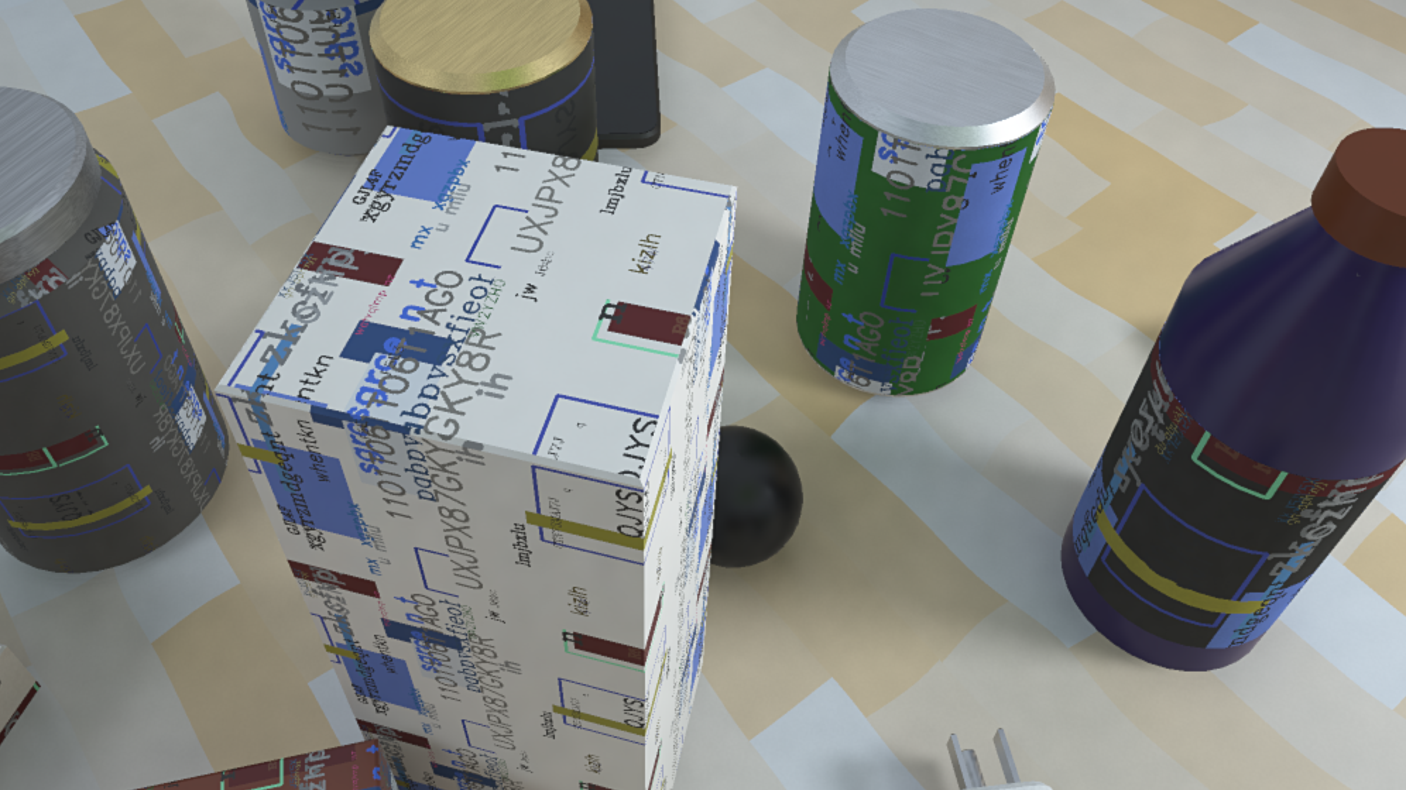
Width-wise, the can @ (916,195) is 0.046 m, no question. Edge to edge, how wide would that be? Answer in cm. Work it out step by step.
Actual size = 4.6 cm, as given
So the width is 4.6 cm.
